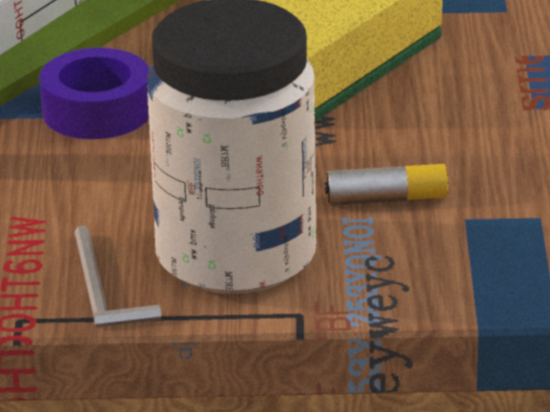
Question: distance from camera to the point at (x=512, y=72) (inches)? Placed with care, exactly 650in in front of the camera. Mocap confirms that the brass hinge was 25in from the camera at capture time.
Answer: 650in can't be right. It looks like about 49.7in.

